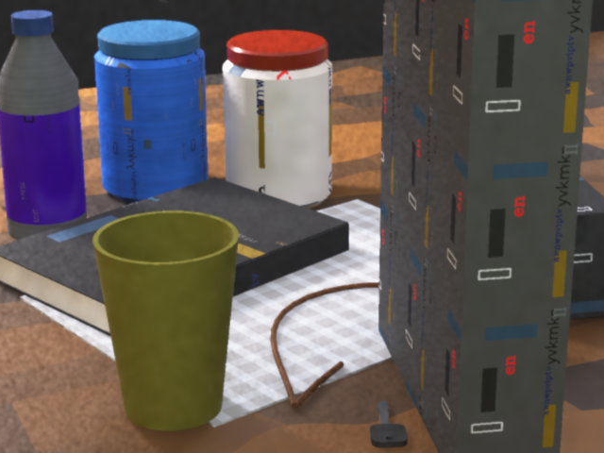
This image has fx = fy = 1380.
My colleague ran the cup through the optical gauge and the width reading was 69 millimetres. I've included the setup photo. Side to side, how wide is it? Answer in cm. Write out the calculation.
Real size = 6.9 cm (given)
So the width is 6.9 cm.
